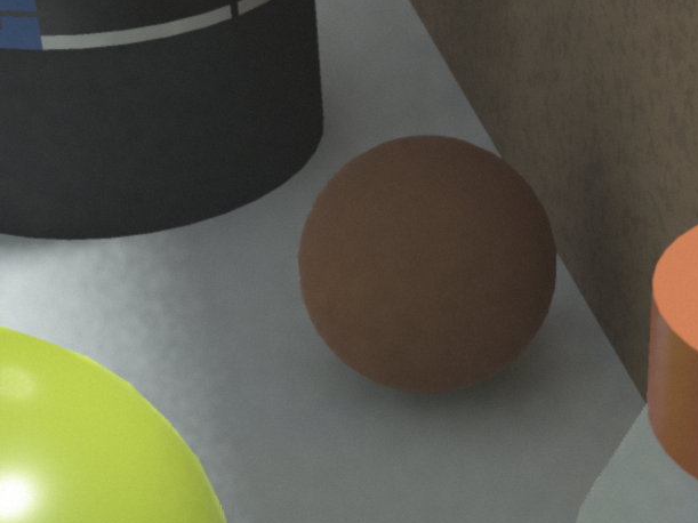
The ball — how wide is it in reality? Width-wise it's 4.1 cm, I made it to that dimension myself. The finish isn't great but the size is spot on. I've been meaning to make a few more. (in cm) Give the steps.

Physical size ≈ 4.1 cm (given)
Answer: 4.1 cm
